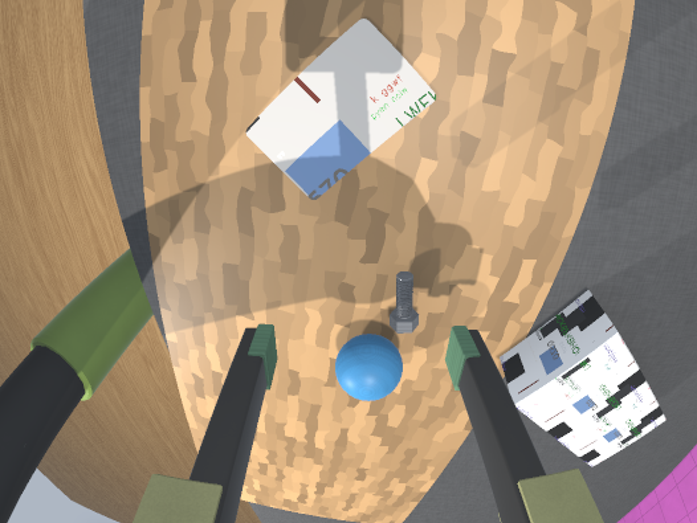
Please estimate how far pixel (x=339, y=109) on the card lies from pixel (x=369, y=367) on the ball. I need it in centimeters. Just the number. 14.1
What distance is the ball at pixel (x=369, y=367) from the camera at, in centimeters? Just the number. 20.4
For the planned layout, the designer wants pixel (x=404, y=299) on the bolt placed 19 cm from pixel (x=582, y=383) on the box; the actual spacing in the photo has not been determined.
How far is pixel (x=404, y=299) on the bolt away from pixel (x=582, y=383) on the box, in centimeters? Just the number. 12.6
